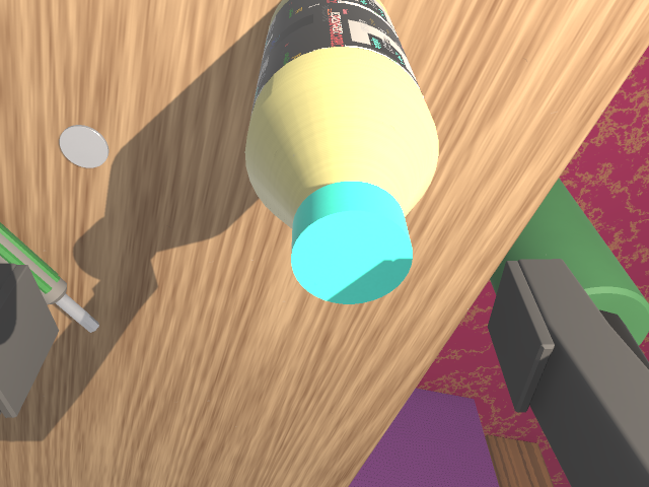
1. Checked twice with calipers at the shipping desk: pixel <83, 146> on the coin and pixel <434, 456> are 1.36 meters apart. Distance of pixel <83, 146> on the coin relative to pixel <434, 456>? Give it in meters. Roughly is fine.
1.36 meters
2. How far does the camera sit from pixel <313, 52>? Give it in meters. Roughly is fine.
0.15 meters from the camera.
